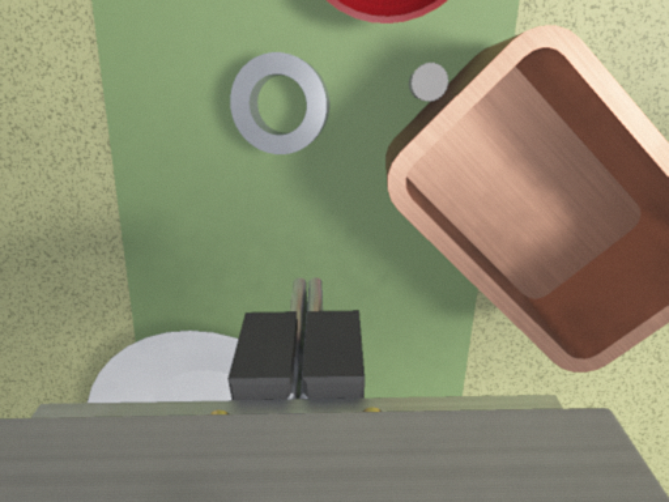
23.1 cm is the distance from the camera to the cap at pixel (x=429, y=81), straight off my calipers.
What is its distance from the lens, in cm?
23.1
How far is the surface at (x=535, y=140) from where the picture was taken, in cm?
25.7
